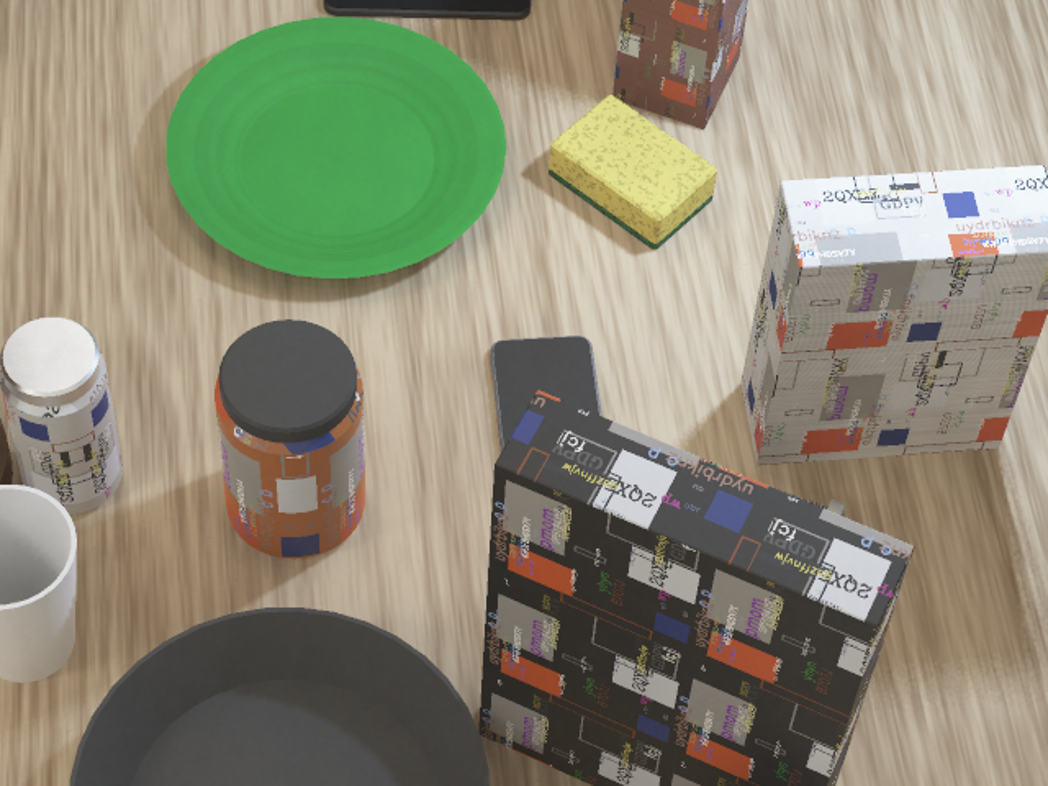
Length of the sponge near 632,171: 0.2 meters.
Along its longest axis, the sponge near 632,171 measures 0.2 meters.
